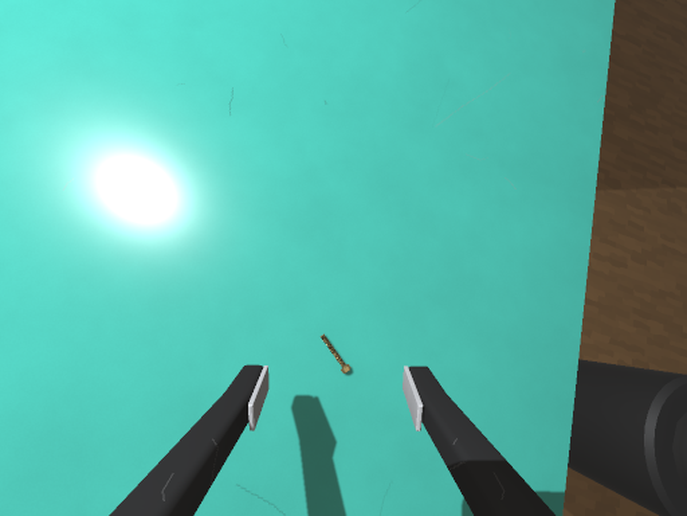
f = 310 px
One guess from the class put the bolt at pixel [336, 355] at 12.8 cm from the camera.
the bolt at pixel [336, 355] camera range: 17.1 cm.
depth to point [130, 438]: 14.9 cm.
